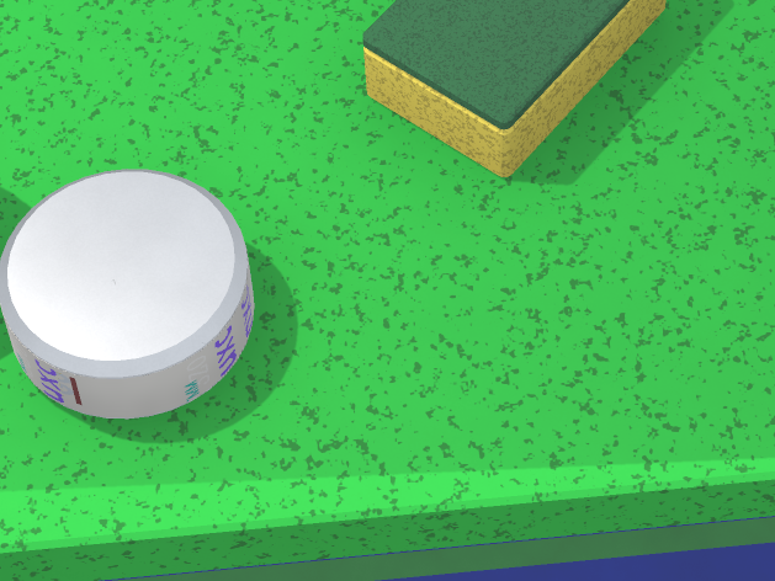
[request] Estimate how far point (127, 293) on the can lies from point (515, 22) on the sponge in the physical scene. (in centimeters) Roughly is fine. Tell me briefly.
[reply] 17 cm or so.
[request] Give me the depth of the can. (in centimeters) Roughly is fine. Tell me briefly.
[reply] 86 cm, roughly.
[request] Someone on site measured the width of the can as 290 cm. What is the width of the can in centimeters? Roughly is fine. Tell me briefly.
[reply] That 290 cm doesn't fit this picture. I'd estimate 8 cm.
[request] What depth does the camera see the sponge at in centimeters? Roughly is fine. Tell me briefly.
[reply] Depth: 93 cm.
